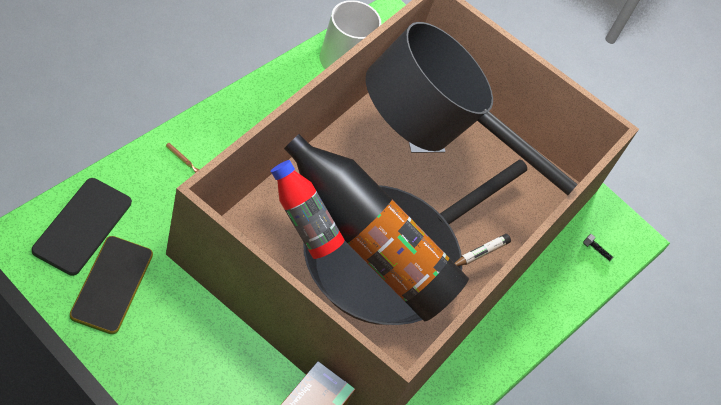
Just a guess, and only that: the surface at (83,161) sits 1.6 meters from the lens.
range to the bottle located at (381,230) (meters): 1.61
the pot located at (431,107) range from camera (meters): 1.66
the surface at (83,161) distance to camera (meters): 2.55
